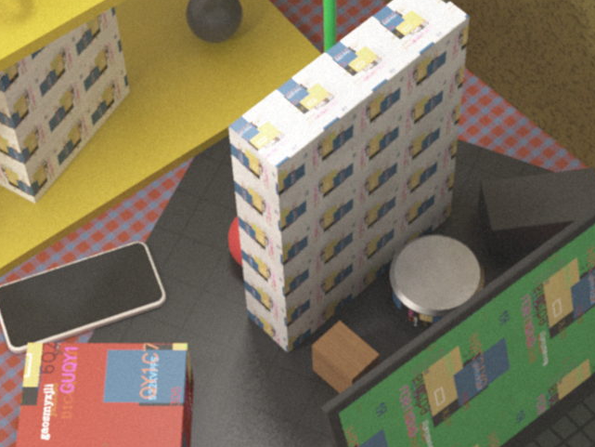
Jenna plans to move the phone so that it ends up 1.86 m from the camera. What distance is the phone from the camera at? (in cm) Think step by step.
Actual size ≈ 14.7 cm
Opposite edges: (1, 322), (156, 270)
Size in the image = √((156 − 1)² + (322 − 270)²) = 163 px
Focal length ≈ 1670 px
Depth = focal length × actual size ÷ size in the image = 1670 × 14.7 ÷ 163 = 150.6 cm
